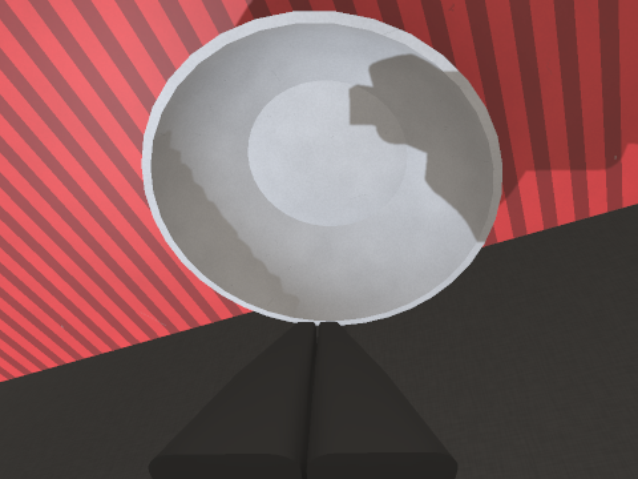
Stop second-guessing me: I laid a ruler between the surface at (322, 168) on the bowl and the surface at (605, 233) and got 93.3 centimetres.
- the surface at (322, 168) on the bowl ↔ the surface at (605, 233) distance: 93.3 centimetres.
